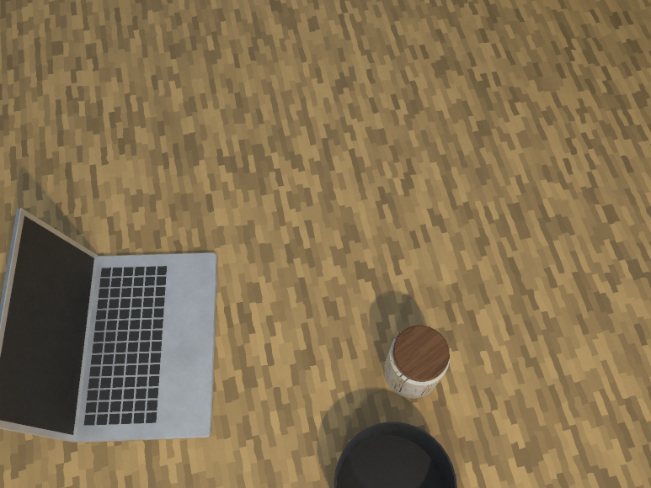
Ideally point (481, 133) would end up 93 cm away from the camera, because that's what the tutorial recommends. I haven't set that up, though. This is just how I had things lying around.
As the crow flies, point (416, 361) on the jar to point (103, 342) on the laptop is 50.9 cm.
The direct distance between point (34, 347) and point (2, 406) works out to 10.2 cm.
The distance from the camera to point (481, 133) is 125.3 cm.
